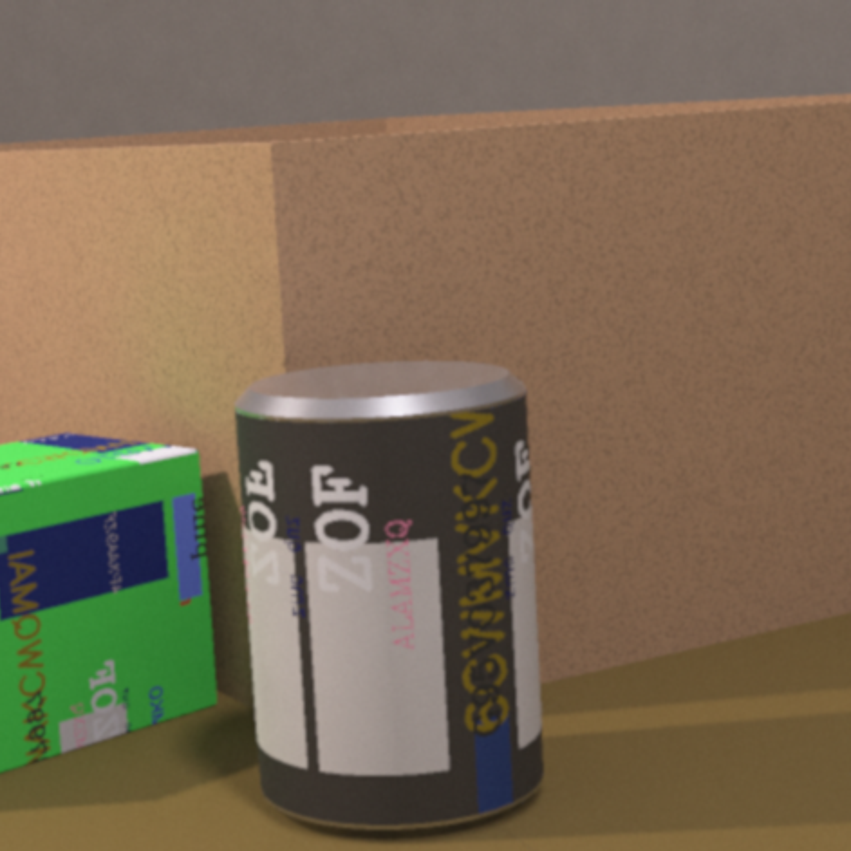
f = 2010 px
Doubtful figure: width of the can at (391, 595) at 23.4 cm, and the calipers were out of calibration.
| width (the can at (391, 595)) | 7.3 cm |
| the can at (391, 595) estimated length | 12.1 cm |
